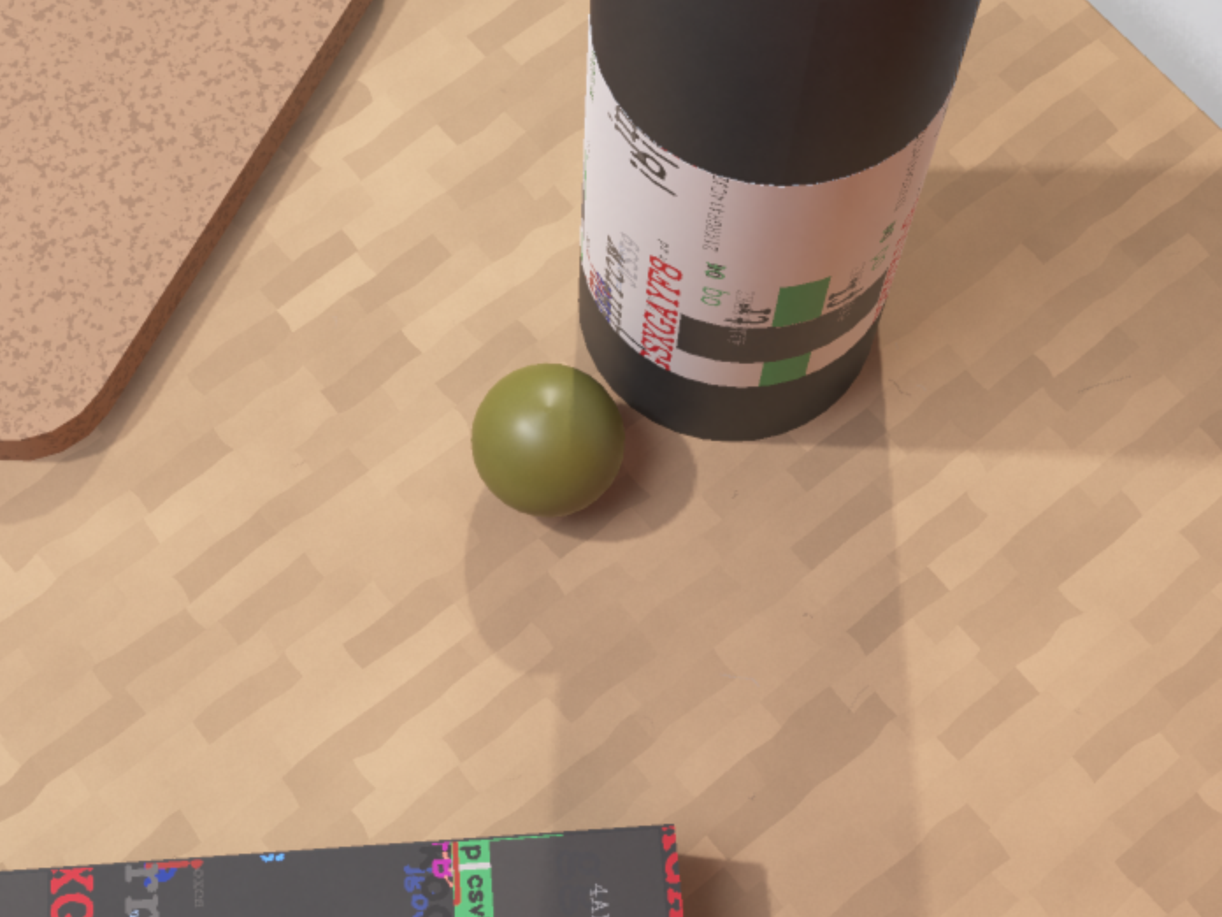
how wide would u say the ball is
About 42 mm
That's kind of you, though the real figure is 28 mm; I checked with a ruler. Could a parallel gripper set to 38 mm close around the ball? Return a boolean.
True
